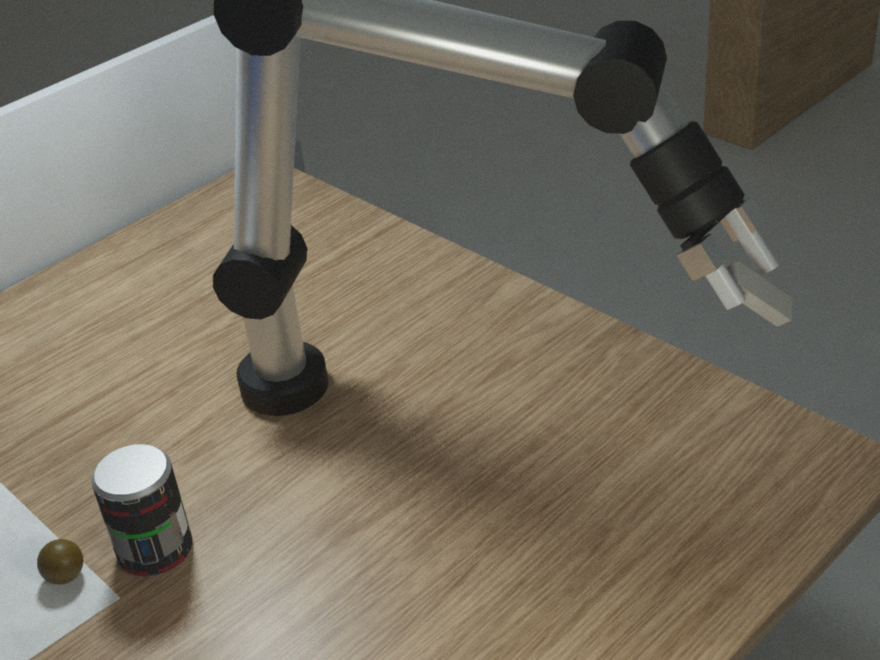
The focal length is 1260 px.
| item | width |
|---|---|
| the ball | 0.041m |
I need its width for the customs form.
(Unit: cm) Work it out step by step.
Real size = 4.1 cm, as given
There's nothing to calculate: the width is 4.1 cm.
